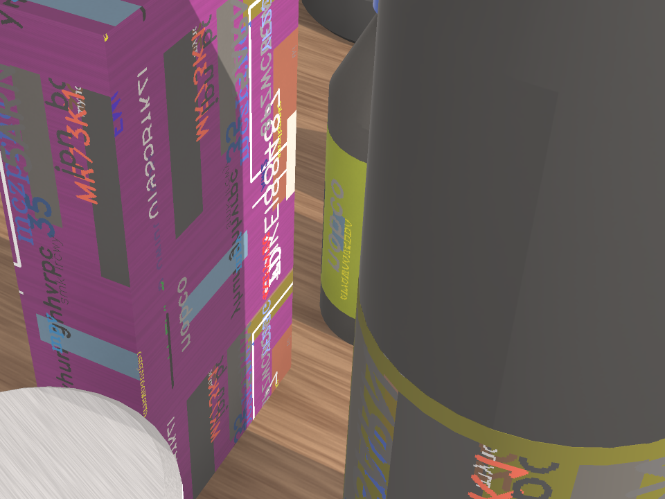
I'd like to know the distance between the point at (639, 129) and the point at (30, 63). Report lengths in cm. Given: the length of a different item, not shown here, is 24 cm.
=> 15.4
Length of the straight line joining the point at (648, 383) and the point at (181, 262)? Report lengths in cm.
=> 15.6
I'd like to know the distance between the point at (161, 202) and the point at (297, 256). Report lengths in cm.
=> 19.9
